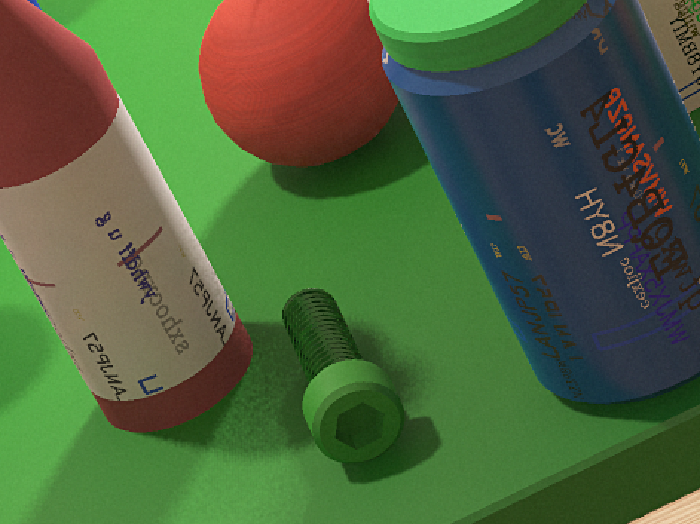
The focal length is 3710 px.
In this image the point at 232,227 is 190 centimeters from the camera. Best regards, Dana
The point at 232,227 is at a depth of 190 centimeters.
